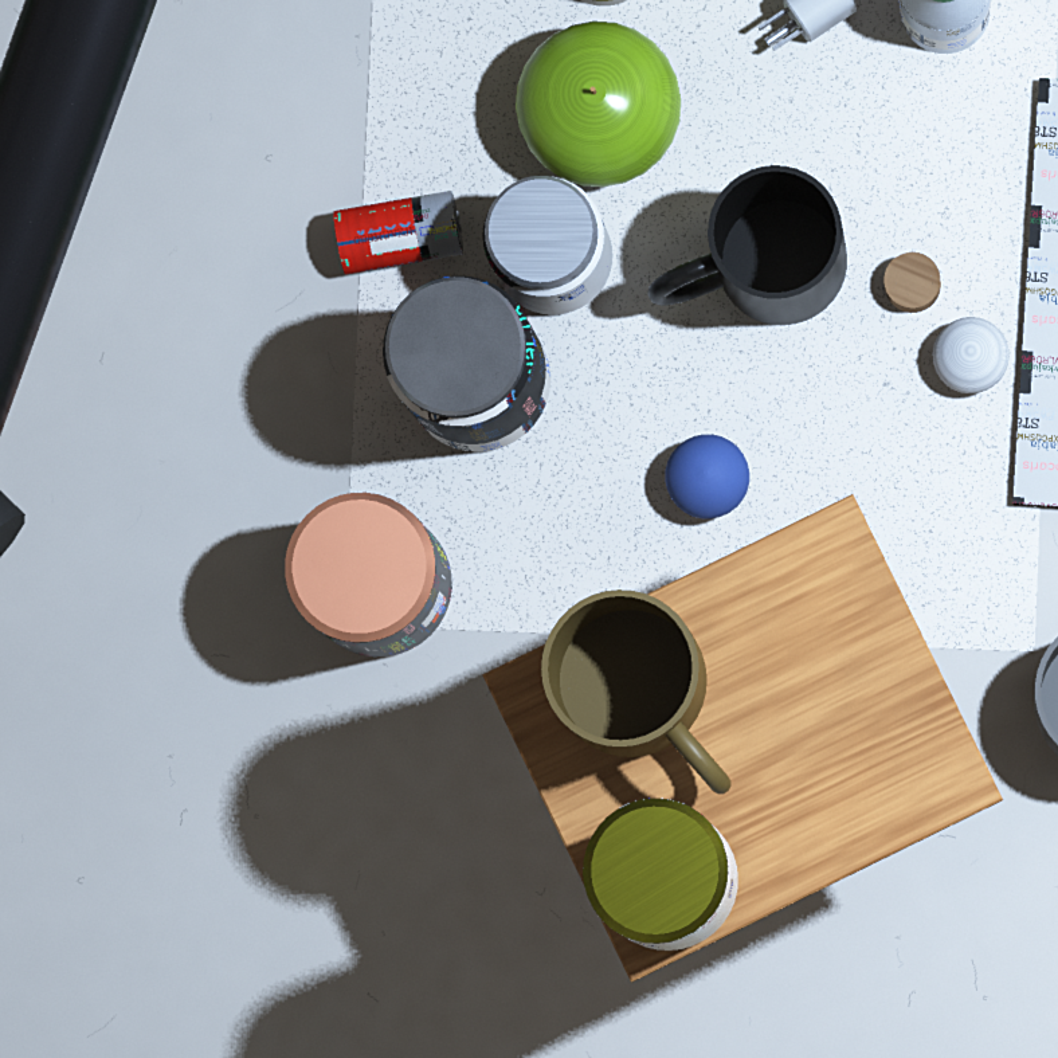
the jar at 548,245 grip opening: 0.06 m
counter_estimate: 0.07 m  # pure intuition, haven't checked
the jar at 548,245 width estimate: 0.06 m
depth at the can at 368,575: 3.25 m
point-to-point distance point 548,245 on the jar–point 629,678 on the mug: 0.26 m
